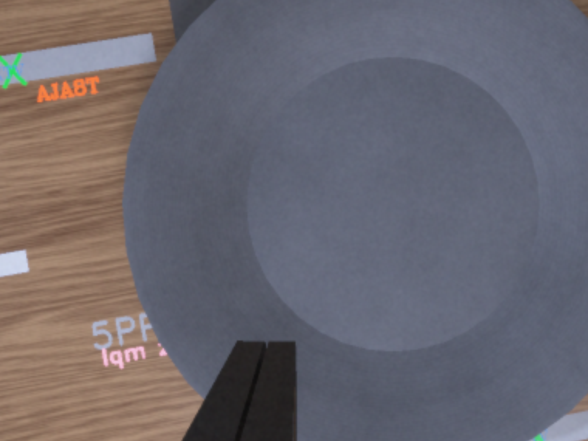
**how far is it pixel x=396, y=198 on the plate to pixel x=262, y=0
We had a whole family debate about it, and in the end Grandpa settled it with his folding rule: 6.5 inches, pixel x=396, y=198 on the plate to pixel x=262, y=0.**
6.5 inches

